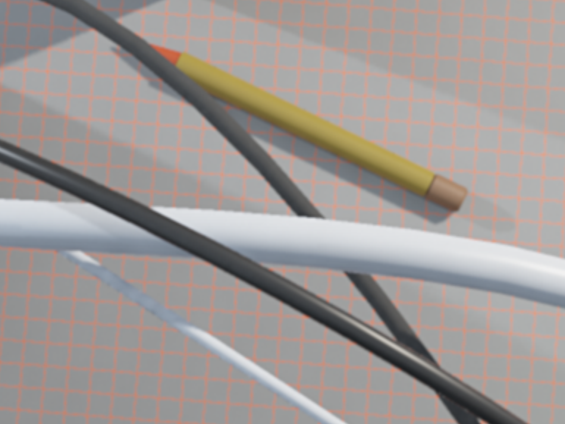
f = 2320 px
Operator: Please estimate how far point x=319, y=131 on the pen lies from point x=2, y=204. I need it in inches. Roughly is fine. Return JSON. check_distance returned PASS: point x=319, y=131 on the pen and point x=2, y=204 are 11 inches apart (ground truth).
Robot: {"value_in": 11}
